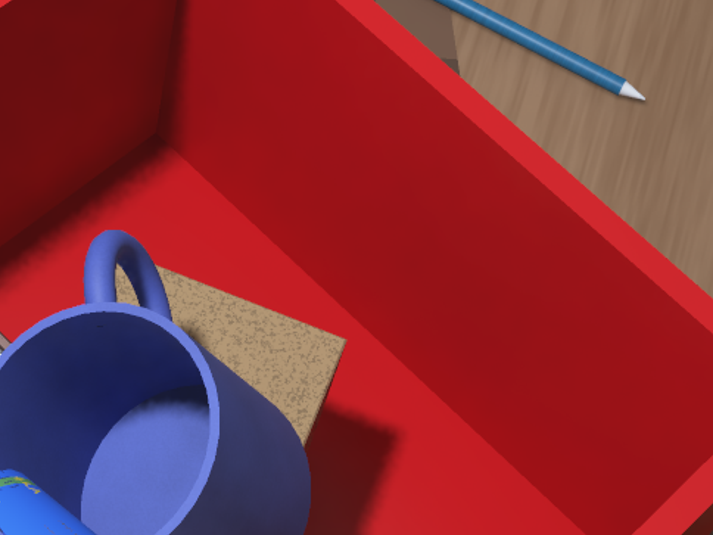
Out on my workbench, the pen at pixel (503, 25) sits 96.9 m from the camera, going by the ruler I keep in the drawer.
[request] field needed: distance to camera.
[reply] I think there's been a mix-up: it looks like 96.9 cm, not 96.9 m.
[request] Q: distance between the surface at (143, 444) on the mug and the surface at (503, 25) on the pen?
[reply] It comes to 34.2 cm.
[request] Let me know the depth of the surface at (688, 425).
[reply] Somewhere near 75.1 cm.
